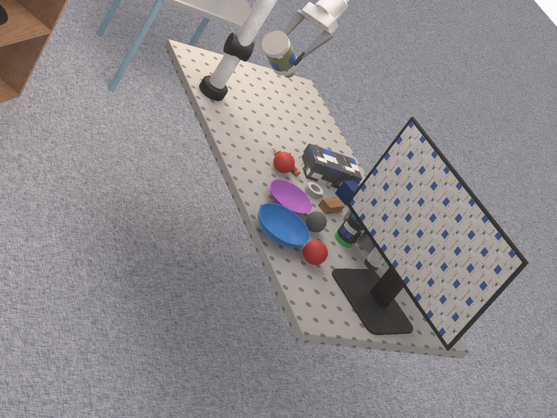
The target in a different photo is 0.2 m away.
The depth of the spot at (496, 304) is 4.41 m.
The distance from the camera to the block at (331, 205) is 2.95 m.
